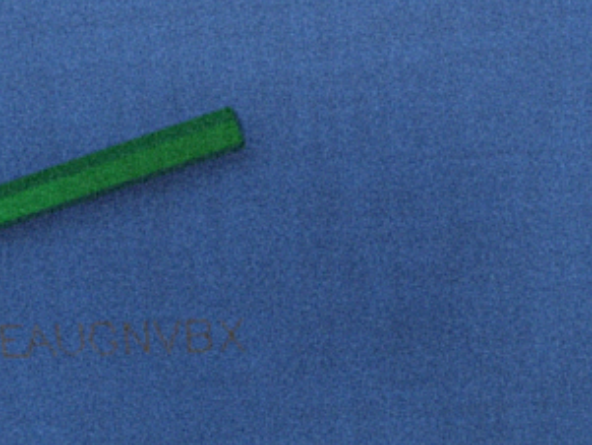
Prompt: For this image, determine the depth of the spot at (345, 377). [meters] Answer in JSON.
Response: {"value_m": 0.137}

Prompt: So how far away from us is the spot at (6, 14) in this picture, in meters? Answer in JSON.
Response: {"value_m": 0.122}

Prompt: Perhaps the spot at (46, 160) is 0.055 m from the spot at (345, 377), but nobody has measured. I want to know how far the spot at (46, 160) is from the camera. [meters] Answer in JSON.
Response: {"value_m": 0.128}

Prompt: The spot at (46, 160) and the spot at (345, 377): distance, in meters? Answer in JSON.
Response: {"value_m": 0.051}

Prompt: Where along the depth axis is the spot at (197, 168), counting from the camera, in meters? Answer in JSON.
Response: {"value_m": 0.128}

